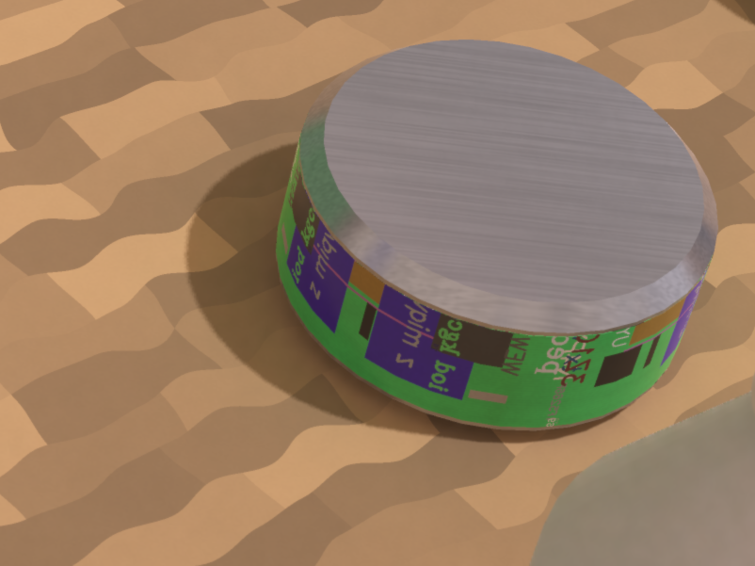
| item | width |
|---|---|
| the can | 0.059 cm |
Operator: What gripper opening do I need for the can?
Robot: 0.059 cm can't be right. It looks like about 8.3 cm.
